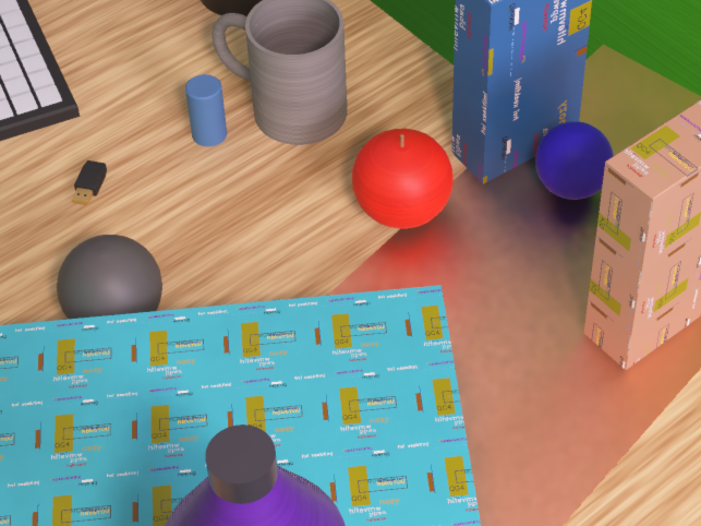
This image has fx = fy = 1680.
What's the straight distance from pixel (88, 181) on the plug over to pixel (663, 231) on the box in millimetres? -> around 440 millimeters
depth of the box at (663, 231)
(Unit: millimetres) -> around 1037 millimeters
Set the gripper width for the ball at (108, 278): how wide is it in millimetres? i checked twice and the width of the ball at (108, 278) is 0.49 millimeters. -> About 67 millimeters, going by the photo. Is 0.49 millimeters a typo?
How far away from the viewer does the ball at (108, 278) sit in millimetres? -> around 1098 millimeters
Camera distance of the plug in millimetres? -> around 1231 millimeters
